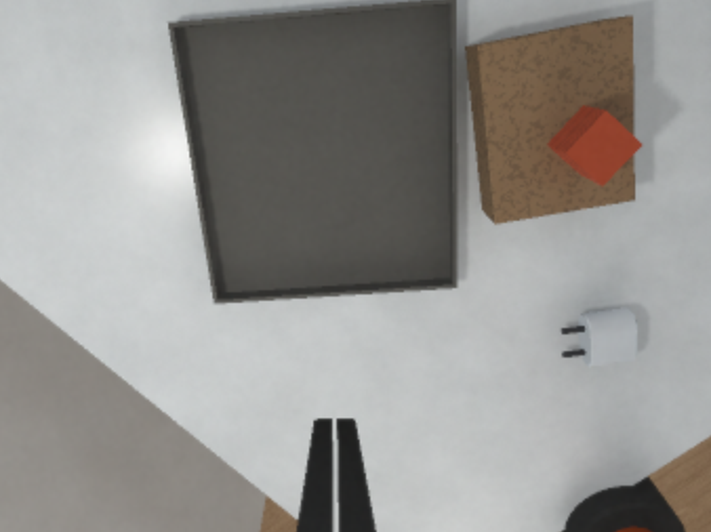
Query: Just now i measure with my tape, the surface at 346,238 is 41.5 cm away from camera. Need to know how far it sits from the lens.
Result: 41.5 cm.
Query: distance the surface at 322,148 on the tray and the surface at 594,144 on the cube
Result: 17.6 cm.
